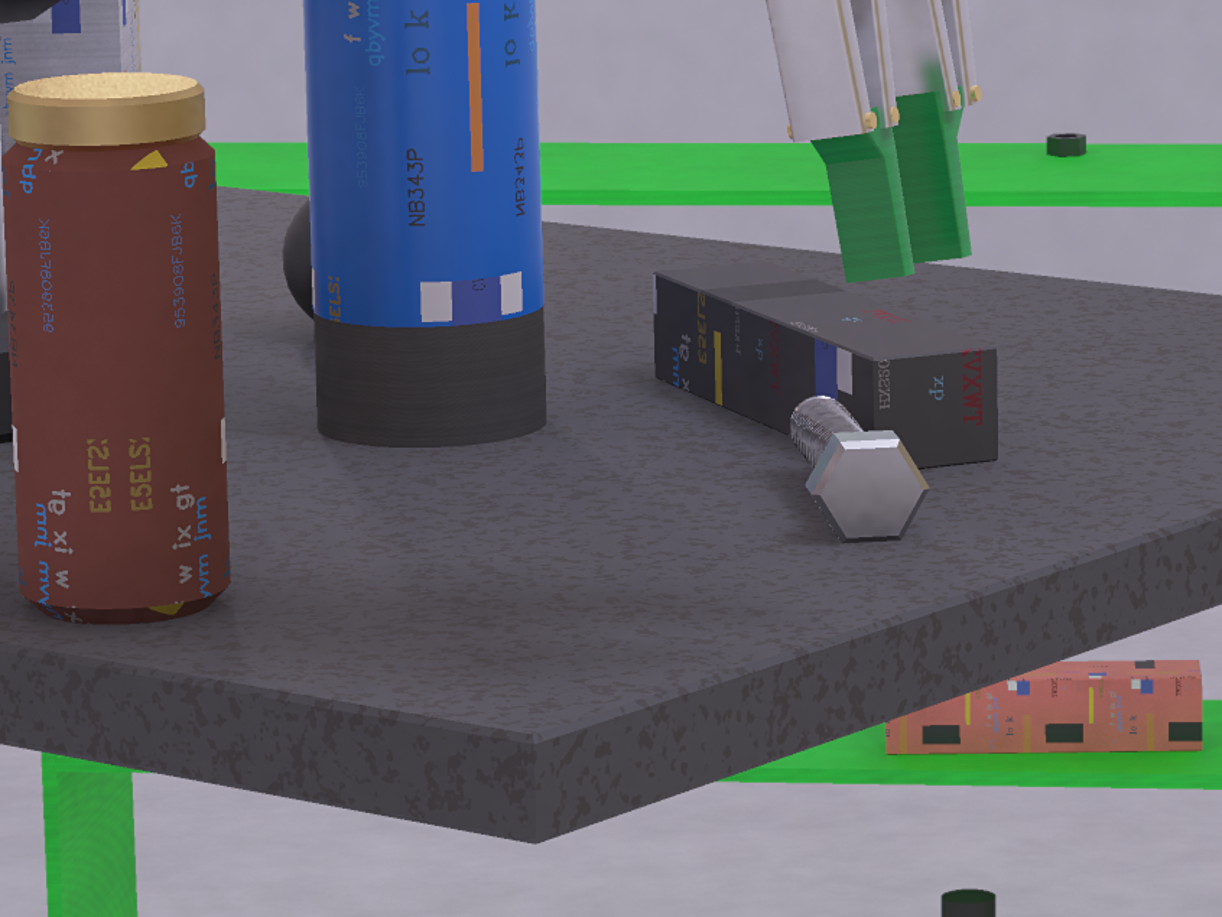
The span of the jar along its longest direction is 0.16 metres.
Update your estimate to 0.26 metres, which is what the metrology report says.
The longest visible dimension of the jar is 0.26 metres.
